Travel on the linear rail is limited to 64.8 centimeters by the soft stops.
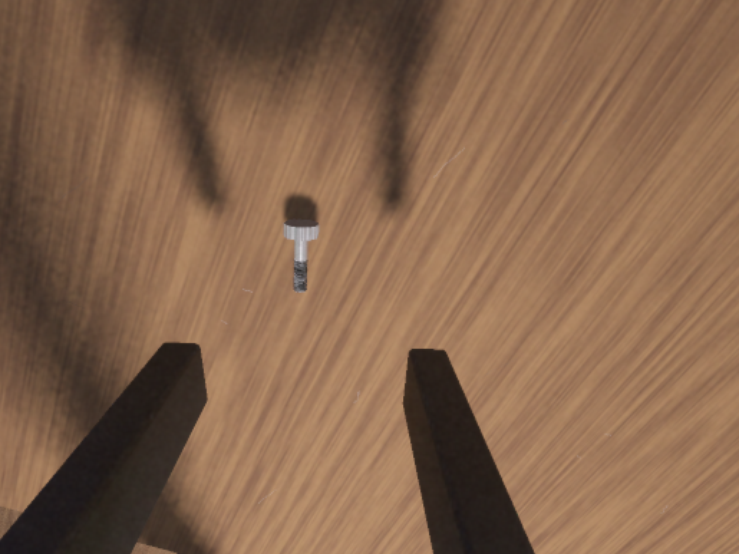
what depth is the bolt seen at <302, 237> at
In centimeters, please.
14.4 centimeters
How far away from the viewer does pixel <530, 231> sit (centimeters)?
16.5 centimeters
